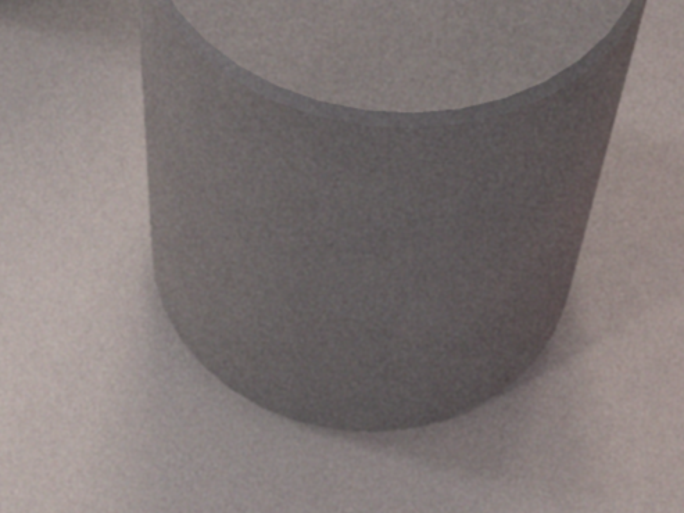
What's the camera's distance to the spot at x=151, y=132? The spot at x=151, y=132 sits about 26.9 centimetres away.
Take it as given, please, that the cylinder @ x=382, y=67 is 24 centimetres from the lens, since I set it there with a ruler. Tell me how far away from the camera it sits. Depth: 24 centimetres.
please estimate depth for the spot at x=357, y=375 28.7 centimetres.
